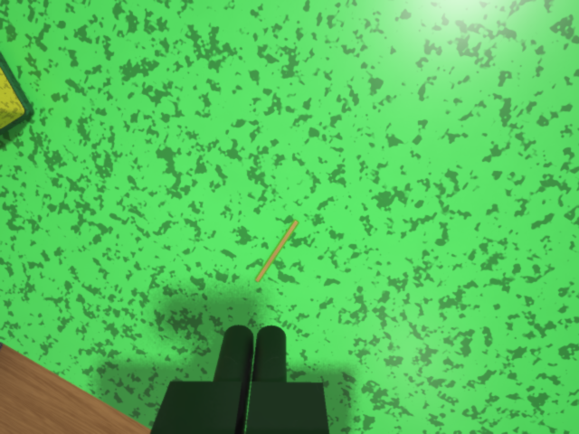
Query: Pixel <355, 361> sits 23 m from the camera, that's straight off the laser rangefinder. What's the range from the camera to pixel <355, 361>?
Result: 23 m can't be right. It looks like about 23 cm.
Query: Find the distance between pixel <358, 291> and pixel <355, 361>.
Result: About 4.6 cm.
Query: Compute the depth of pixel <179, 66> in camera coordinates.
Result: About 20.7 cm.
